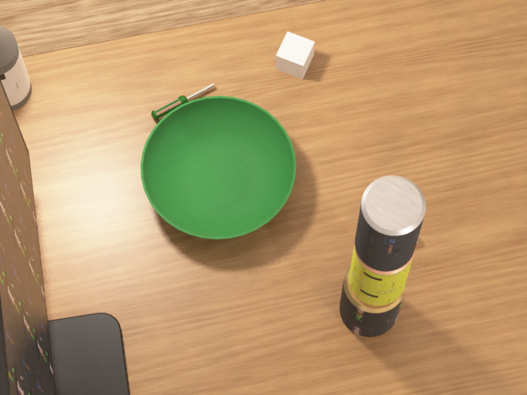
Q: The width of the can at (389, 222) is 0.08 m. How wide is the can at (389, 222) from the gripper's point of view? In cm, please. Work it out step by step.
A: Actual size = 8.0 cm (from the question)
There's nothing to calculate: the width is 8.0 cm.
